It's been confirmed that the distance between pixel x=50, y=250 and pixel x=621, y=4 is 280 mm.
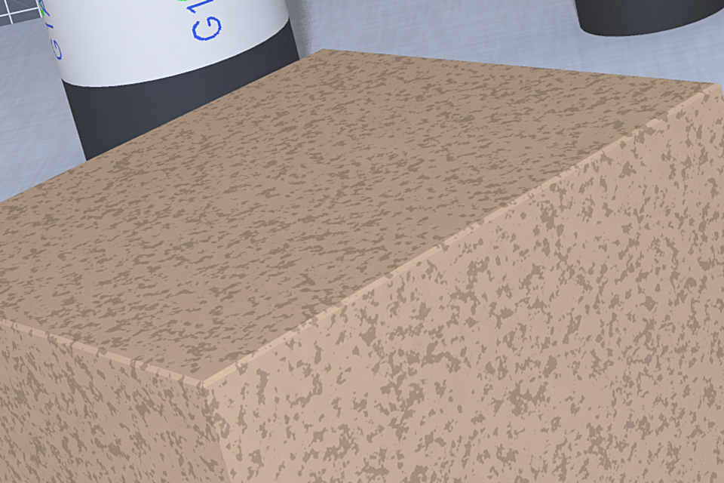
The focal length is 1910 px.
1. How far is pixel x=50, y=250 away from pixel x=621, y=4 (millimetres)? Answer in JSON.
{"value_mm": 280}
